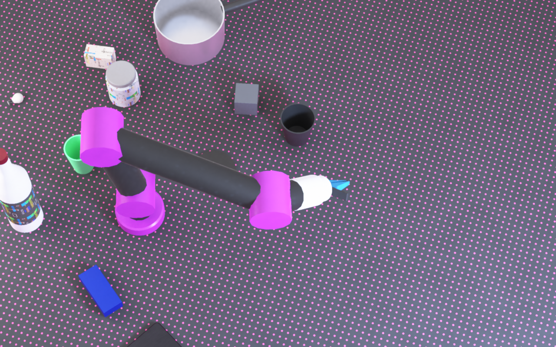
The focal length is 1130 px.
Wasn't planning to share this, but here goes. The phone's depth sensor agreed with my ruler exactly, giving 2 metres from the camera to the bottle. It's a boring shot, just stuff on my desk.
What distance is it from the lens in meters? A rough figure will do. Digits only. 2
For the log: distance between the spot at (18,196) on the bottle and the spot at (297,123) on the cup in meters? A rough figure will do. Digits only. 0.6
